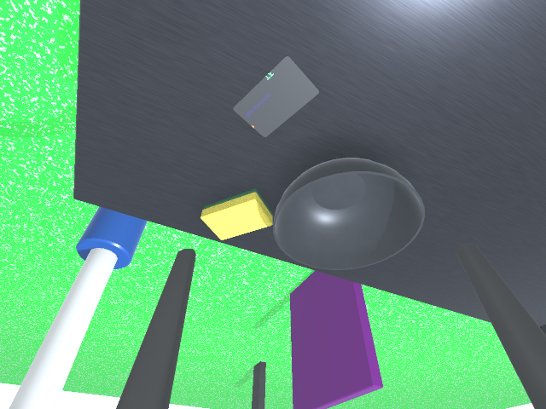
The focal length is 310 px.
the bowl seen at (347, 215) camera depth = 47 cm
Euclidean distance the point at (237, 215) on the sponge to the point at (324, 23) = 26 cm
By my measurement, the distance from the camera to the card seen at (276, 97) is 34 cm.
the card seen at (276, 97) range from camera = 34 cm
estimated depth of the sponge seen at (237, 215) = 44 cm
